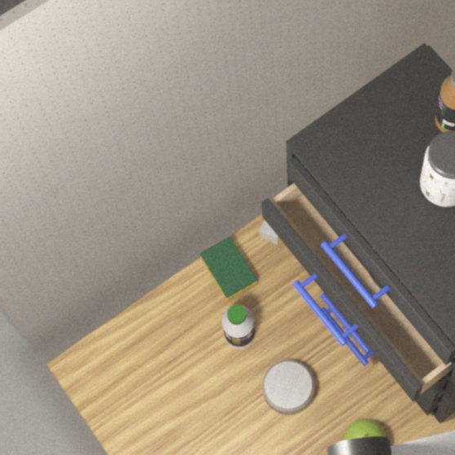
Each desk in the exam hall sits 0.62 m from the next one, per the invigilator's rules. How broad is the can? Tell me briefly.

The can: about 0.08 m.

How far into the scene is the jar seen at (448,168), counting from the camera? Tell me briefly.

Its depth is about 1.8 m.

